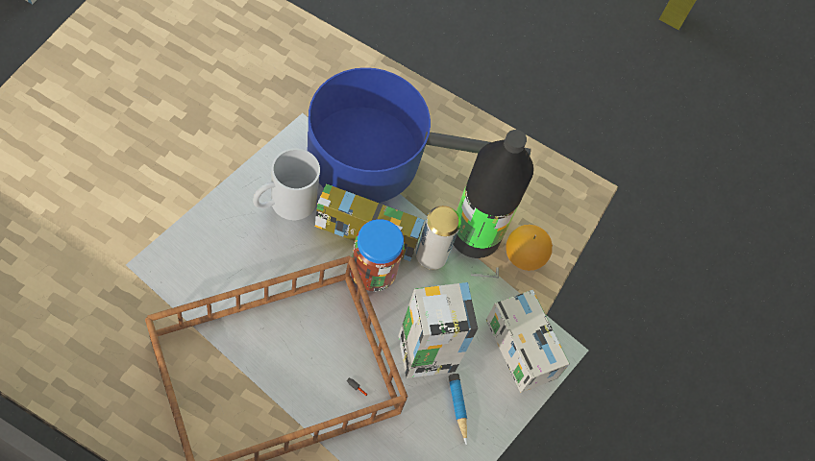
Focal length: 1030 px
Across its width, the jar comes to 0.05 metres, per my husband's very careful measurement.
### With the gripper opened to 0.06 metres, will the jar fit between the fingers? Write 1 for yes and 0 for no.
1

